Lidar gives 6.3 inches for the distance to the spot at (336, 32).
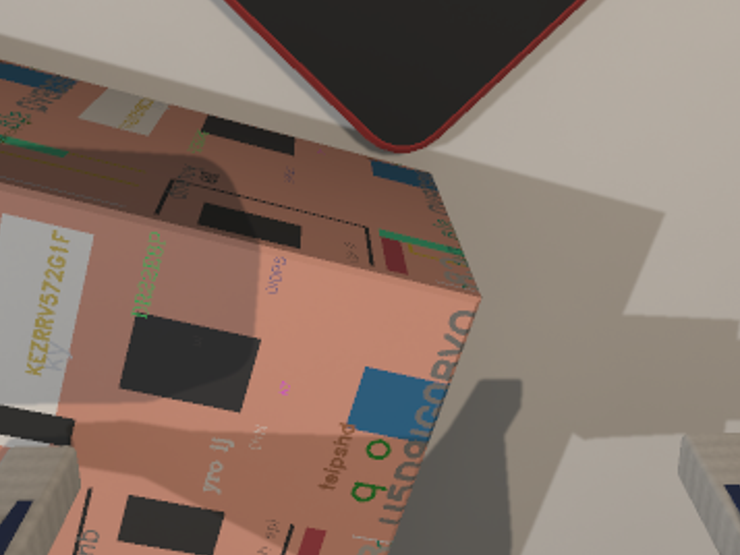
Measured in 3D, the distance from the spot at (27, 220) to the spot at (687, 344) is 6 inches.
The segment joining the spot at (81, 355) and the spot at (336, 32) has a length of 3 inches.
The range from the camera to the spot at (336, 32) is 6.3 inches.
